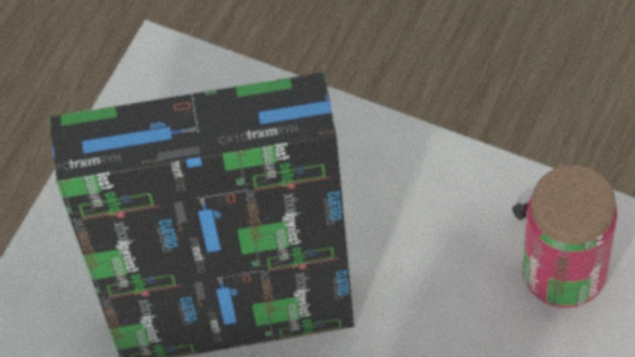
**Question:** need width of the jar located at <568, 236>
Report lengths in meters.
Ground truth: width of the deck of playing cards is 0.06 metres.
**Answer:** about 0.07 metres

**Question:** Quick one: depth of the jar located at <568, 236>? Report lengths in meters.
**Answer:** about 1.5 metres

